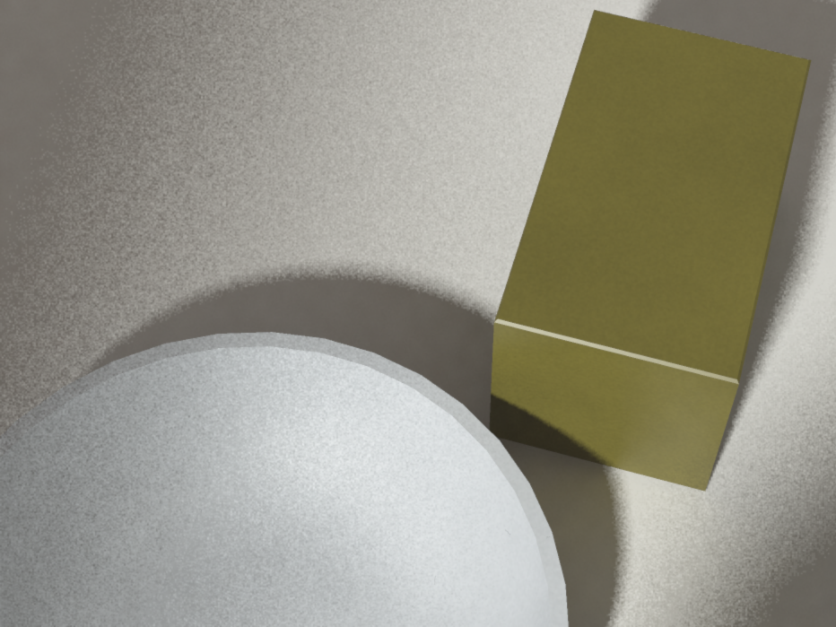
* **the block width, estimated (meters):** 0.04
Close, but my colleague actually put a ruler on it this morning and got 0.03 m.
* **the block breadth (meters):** 0.03
